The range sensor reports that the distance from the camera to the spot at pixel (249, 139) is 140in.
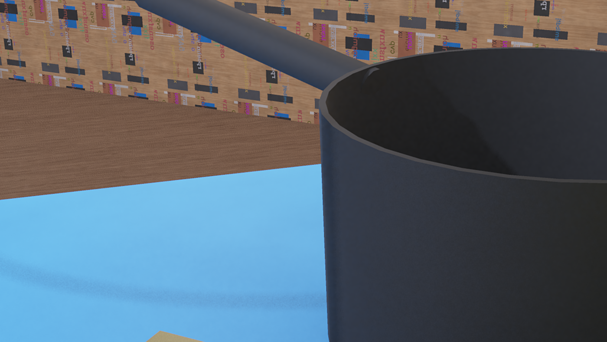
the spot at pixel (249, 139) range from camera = 140in
